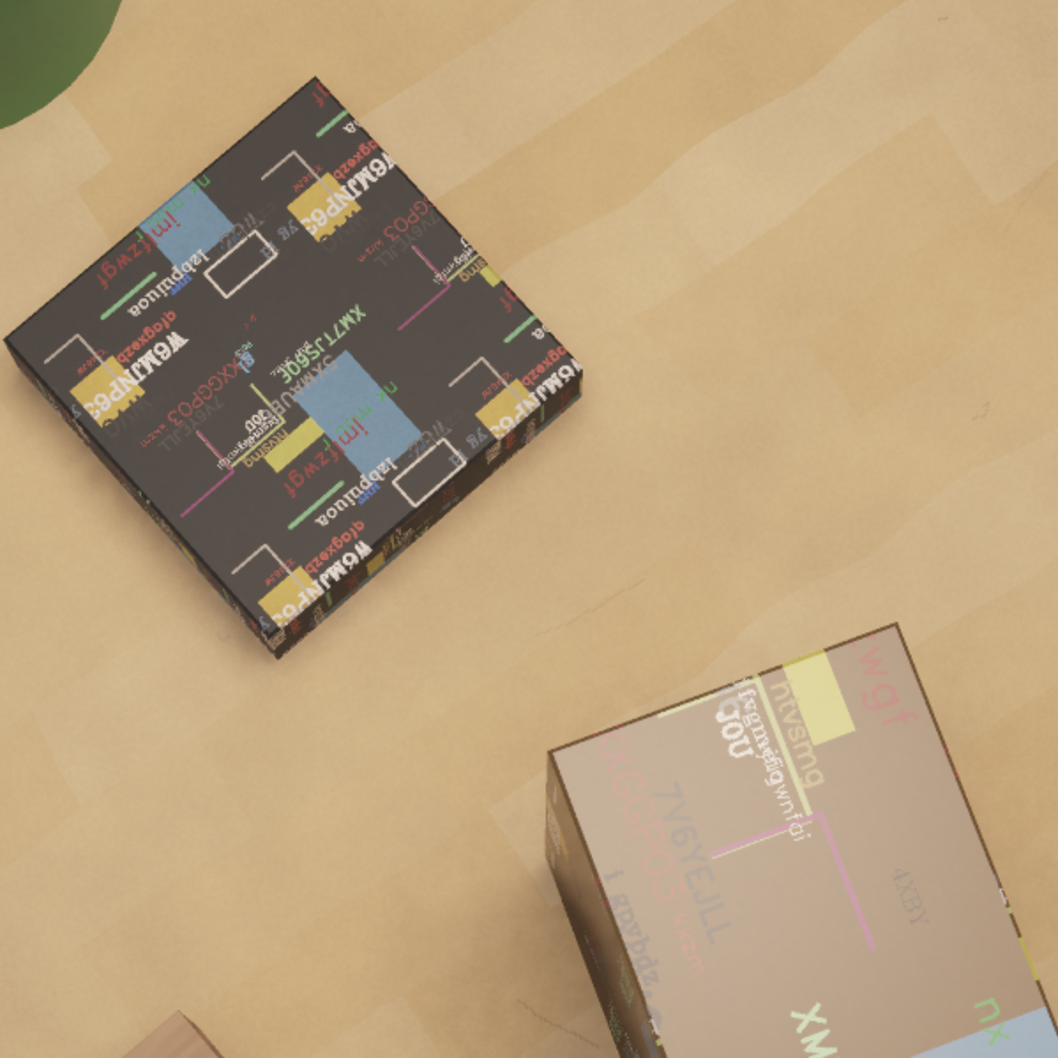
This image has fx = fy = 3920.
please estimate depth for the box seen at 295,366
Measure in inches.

31.9 in

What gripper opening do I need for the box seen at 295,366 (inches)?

3.4 in

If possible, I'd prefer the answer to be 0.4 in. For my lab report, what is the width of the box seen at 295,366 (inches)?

3.4 in

